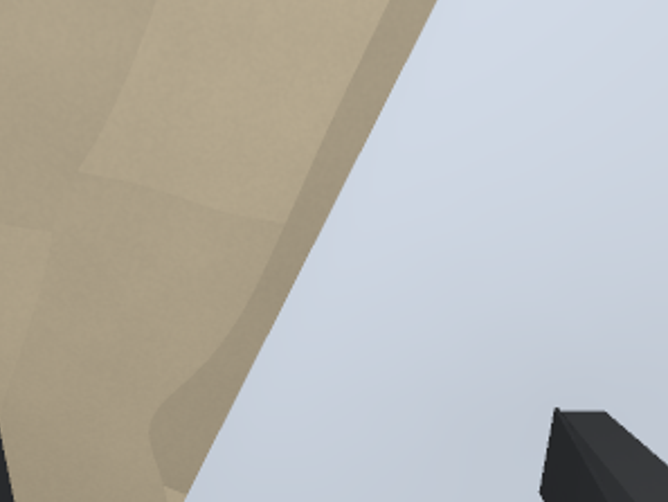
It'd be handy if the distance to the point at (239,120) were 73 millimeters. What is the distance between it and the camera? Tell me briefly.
The point at (239,120) sits about 93 millimeters away.

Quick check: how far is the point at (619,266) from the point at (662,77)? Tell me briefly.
About 29 millimeters apart.

